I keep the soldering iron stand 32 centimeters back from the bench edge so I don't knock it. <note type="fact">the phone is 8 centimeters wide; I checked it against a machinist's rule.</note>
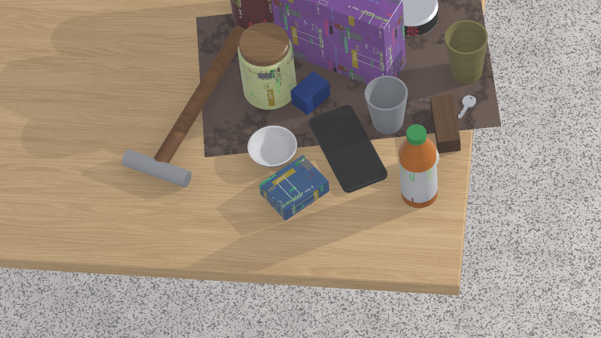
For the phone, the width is 8 centimeters.
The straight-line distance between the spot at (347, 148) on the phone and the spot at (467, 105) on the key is 22 centimeters.
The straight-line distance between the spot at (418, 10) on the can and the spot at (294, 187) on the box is 42 centimeters.
